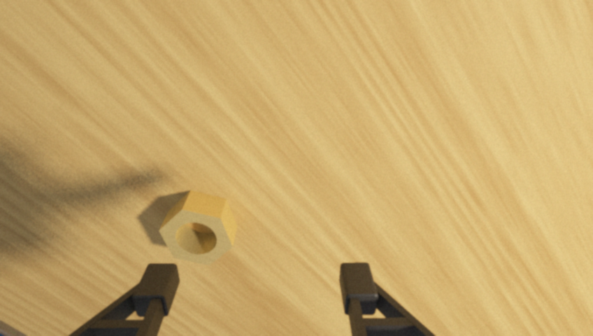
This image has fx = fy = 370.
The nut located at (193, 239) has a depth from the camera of 23.8 cm.
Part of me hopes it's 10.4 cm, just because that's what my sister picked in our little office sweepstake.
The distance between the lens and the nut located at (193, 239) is 23.8 cm.
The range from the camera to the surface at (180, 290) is 27.4 cm.
